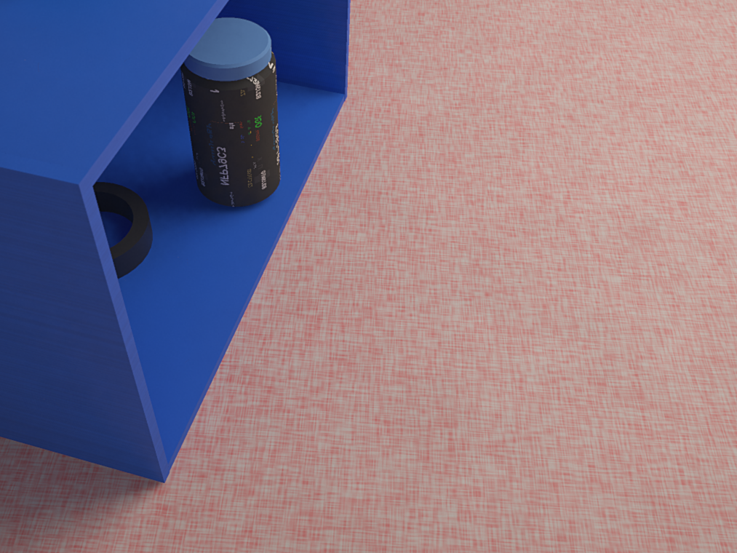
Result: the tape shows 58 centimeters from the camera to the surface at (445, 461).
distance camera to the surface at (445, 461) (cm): 58
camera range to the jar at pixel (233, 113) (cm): 64
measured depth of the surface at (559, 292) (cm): 69
